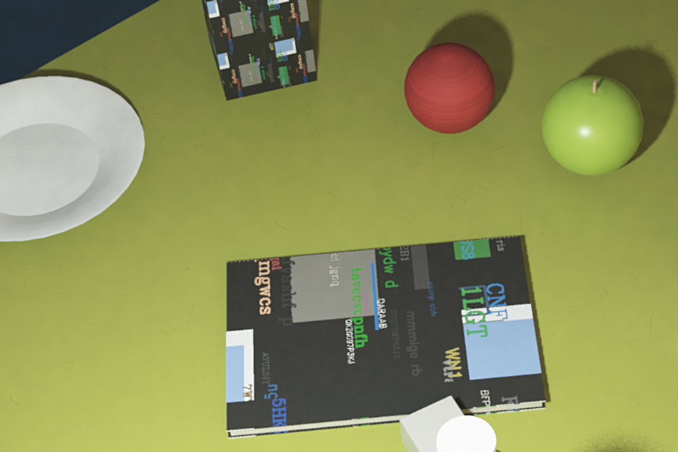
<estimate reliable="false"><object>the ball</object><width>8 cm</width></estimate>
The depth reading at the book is 103 cm.
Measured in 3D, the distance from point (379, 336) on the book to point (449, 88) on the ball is 20 cm.
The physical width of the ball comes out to 6 cm.
